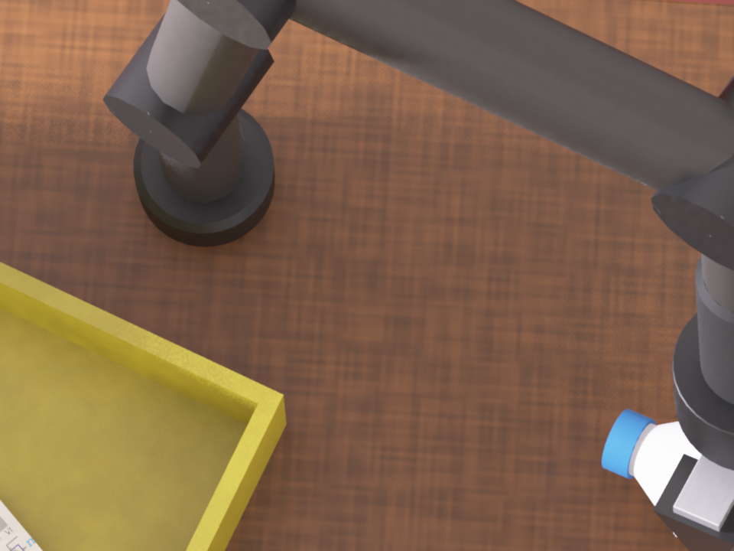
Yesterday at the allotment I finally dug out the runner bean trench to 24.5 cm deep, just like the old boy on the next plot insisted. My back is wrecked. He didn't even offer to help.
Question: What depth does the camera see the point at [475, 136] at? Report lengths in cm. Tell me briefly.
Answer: Approximately 135.1 cm.

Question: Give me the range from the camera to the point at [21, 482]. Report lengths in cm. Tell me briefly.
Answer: Around 130.3 cm.

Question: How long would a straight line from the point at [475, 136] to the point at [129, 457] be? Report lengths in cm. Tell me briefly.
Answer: Around 23.9 cm.

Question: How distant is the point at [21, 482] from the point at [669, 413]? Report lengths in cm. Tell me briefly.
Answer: Looks like 32.2 cm.

